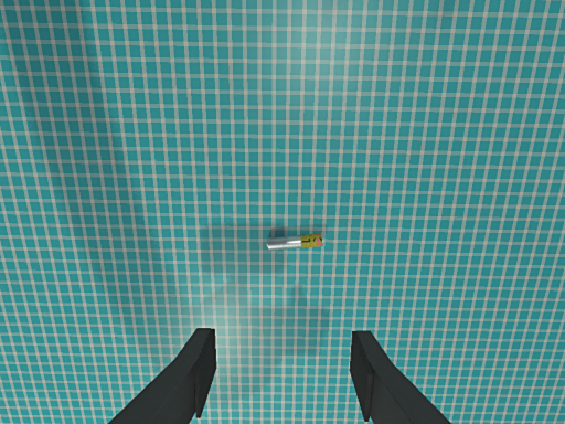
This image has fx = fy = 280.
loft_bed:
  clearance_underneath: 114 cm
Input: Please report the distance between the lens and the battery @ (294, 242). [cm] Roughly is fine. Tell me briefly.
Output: 22 cm.
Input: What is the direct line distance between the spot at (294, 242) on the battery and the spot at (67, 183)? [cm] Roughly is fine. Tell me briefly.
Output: Somewhere around 19 cm.
